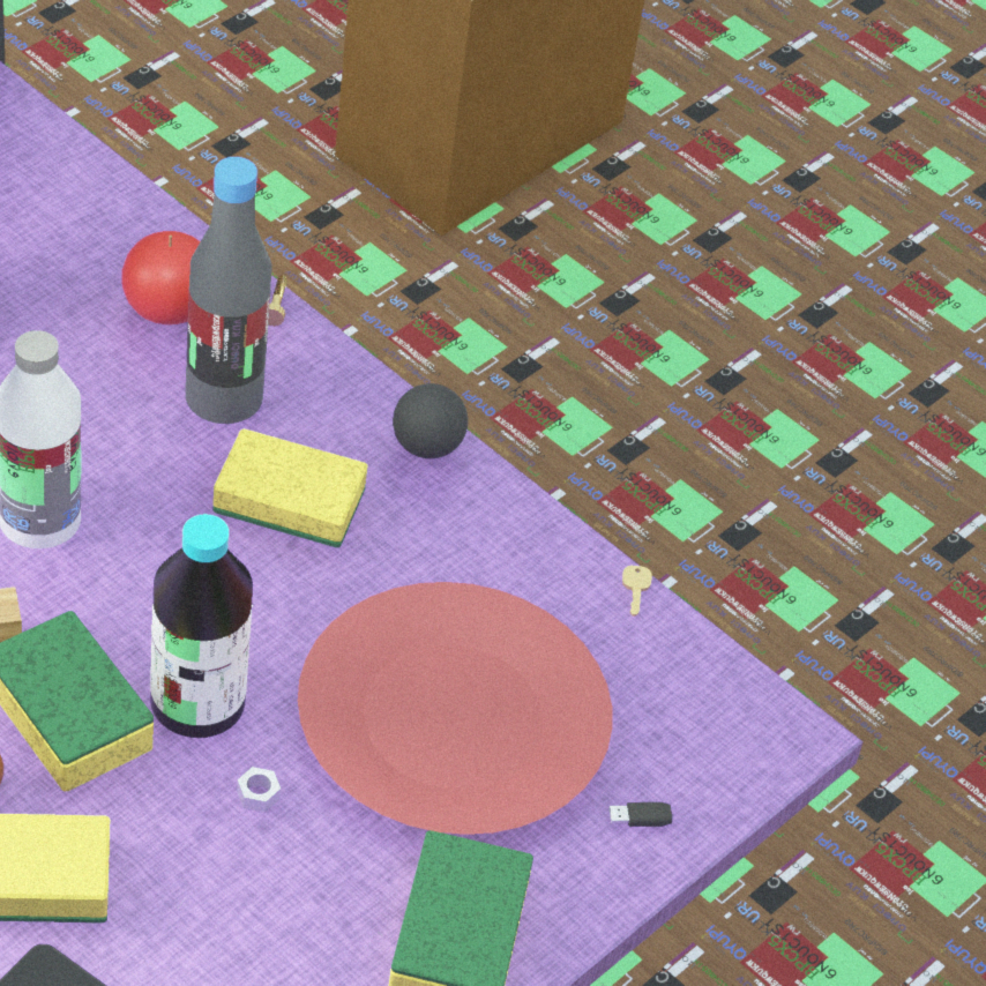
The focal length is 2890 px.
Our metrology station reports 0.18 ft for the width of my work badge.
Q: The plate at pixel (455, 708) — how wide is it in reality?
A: About 0.7 ft.
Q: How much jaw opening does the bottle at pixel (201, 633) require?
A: That'd be about 0.2 ft.
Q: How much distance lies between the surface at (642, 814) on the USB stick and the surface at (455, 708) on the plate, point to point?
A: About 0.5 ft apart.
